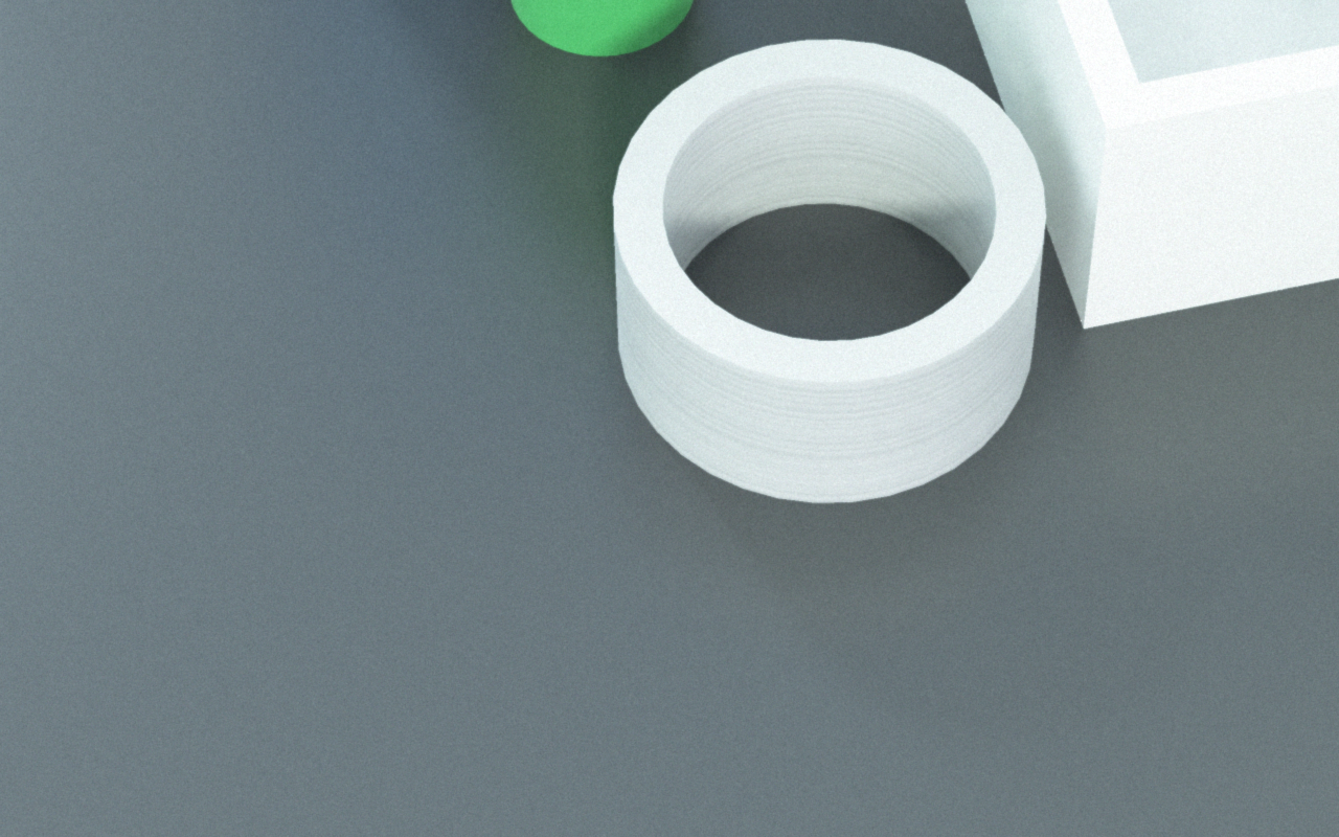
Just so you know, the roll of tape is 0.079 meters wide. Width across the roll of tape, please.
0.079 meters
